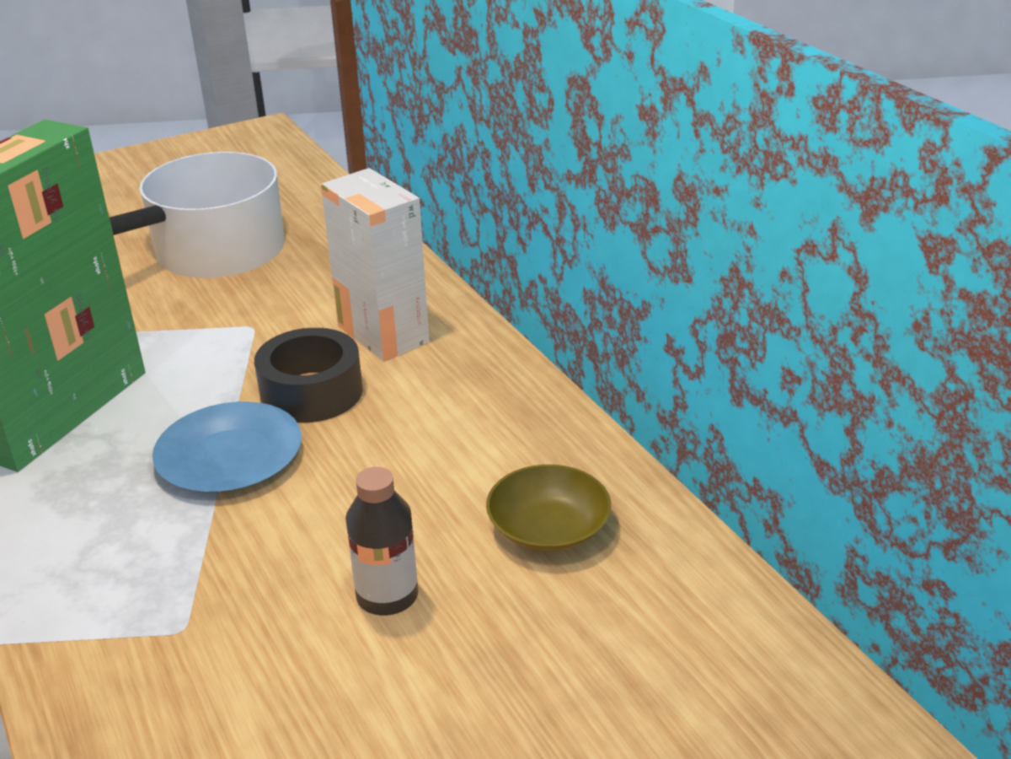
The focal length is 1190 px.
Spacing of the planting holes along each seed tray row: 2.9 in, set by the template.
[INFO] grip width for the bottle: 2 in
